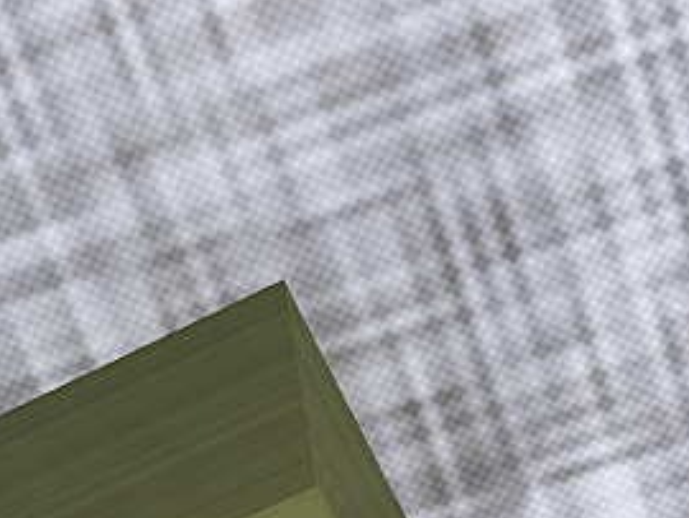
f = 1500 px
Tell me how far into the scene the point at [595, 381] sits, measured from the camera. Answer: roughly 175mm
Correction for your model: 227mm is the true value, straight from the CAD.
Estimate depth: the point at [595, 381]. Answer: 227mm
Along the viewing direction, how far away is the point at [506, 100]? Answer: roughly 213mm
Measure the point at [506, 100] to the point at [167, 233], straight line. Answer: roughly 51mm
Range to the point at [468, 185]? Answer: roughly 216mm
